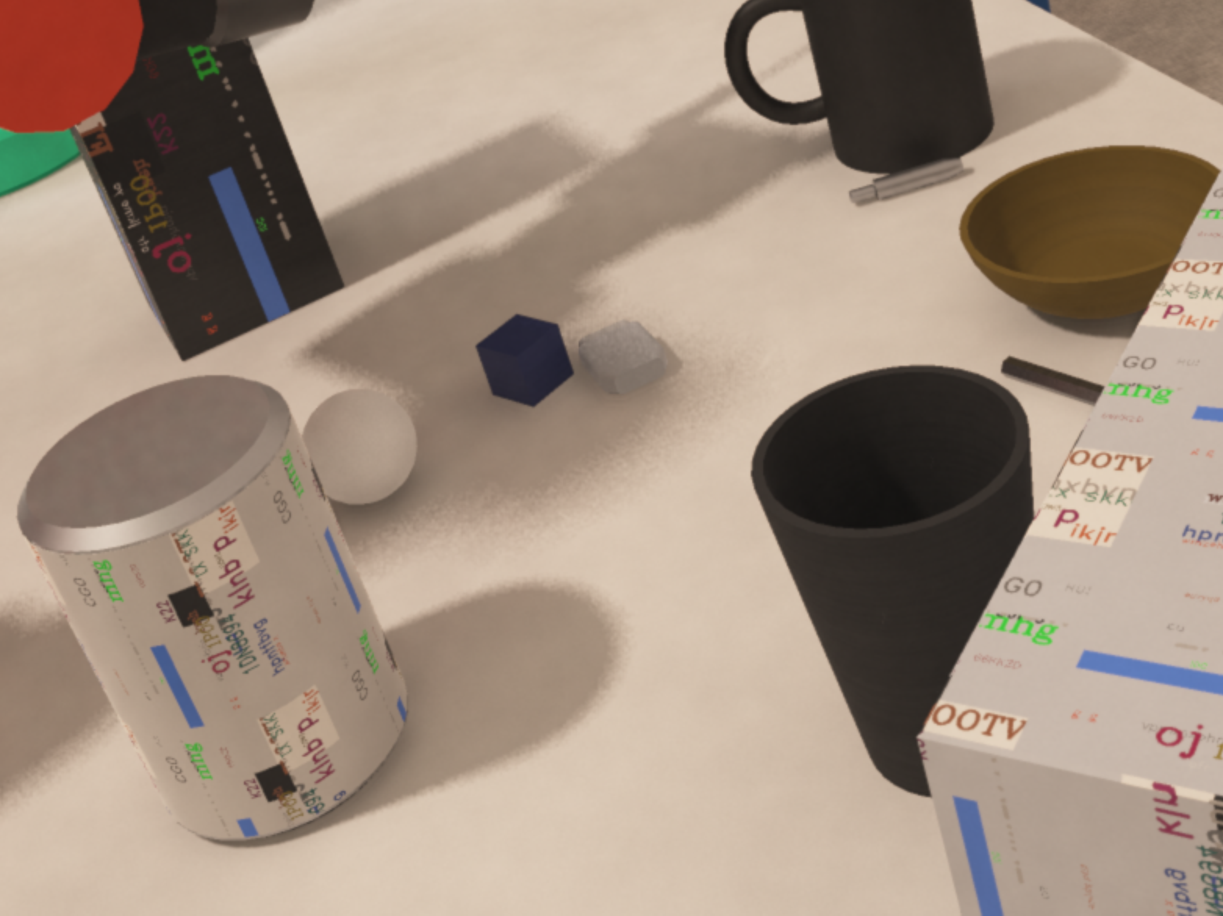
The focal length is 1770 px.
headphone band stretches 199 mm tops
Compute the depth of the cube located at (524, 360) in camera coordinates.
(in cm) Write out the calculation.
Real size ≈ 3.1 cm
Endpoints: (485, 374), (563, 347)
Apparent size = √((563 - 485)² + (374 - 347)²) = 83 px
Distance = focal length × real size / apparent size = 1770 × 3.1 / 83 = 66.1 cm
